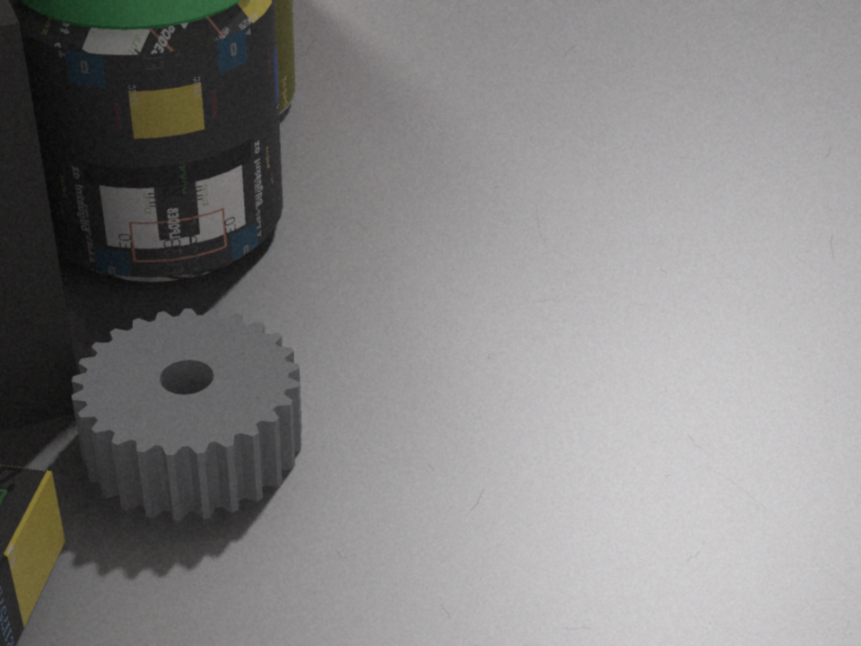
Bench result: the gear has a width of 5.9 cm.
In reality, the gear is 5.9 cm wide.
